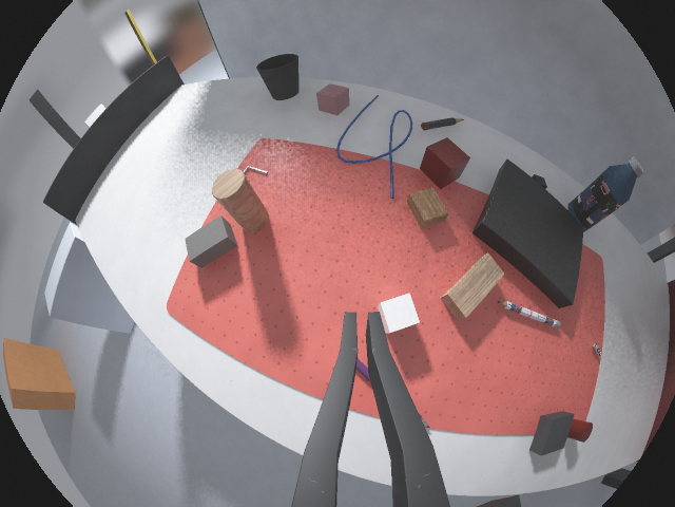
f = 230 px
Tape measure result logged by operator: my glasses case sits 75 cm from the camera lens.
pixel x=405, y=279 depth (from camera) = 24 cm
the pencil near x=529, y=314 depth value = 20 cm
